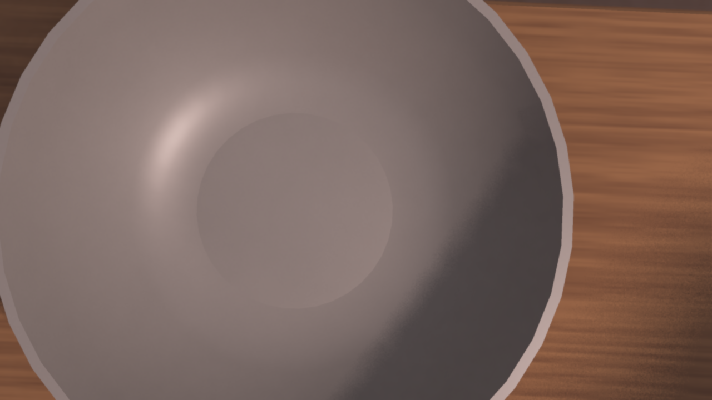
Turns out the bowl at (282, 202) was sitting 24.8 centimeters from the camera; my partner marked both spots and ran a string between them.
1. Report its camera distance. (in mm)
248mm
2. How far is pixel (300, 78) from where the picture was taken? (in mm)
around 247mm
